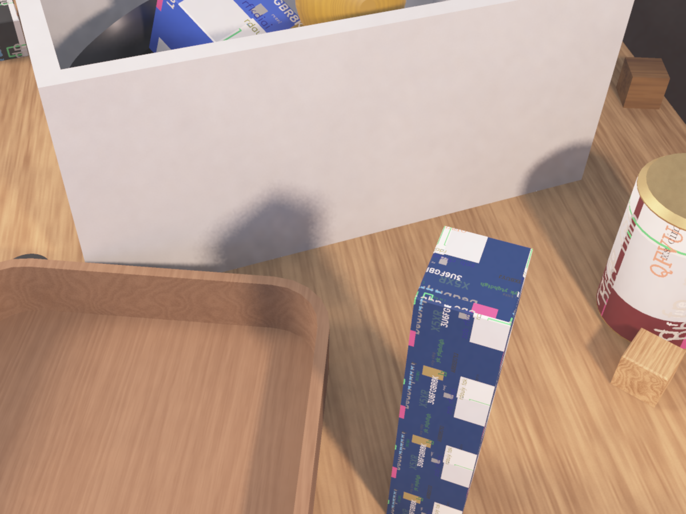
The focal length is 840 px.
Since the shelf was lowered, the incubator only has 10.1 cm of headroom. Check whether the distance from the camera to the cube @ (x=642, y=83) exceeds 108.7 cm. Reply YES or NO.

NO

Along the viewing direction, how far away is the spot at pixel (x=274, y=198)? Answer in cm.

roughly 55.6 cm

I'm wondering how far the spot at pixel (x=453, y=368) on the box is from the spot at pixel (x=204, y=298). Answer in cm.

roughly 22.2 cm

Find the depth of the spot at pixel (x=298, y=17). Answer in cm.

roughly 58 cm

